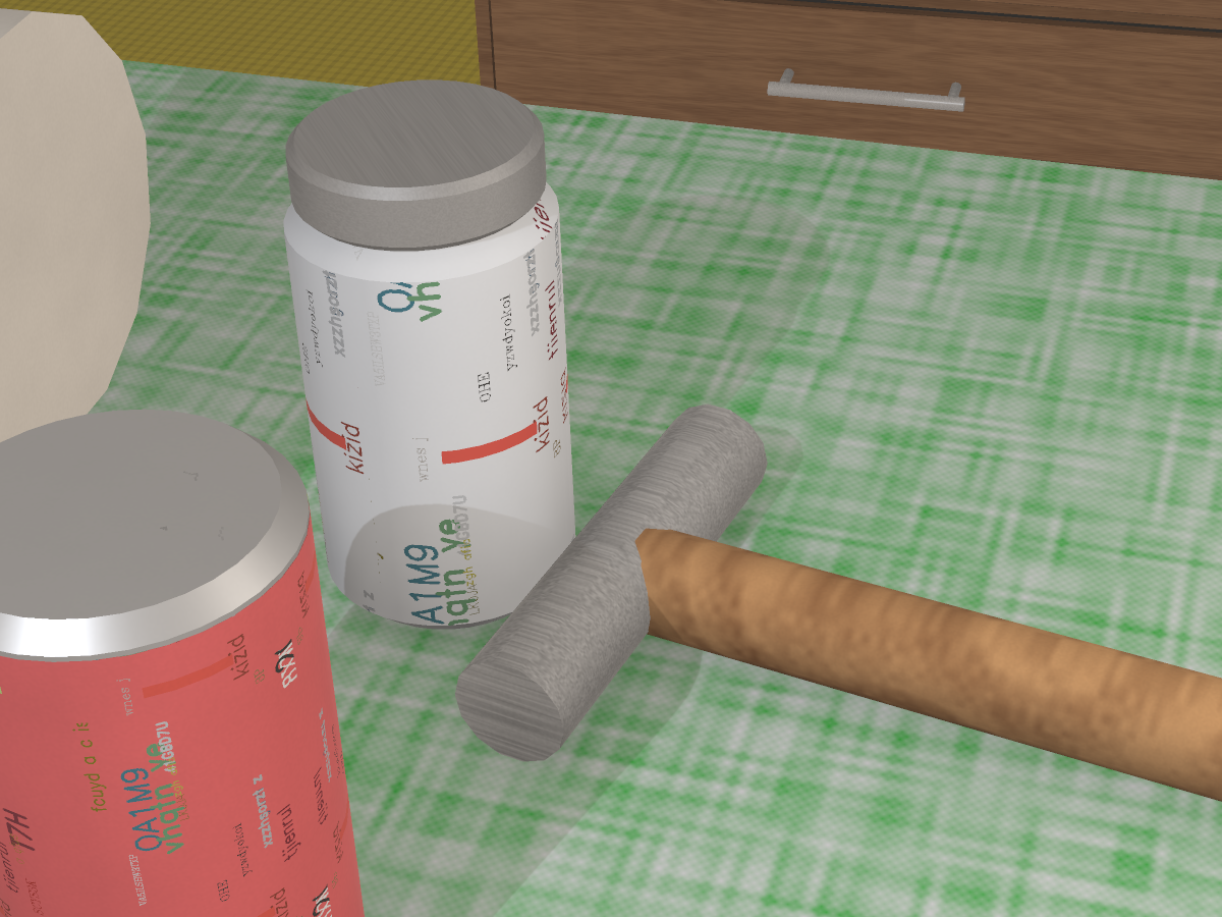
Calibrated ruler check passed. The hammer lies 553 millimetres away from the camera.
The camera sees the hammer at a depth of 553 millimetres.
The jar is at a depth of 536 millimetres.
